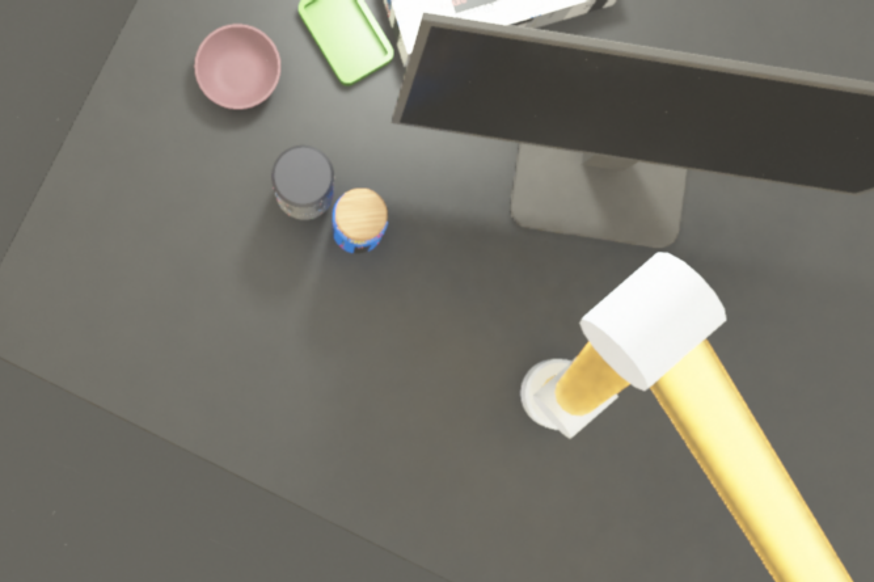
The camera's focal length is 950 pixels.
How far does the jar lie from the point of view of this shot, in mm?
roughly 1090 millimeters
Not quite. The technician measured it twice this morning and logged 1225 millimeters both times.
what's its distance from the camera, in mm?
1225 millimeters
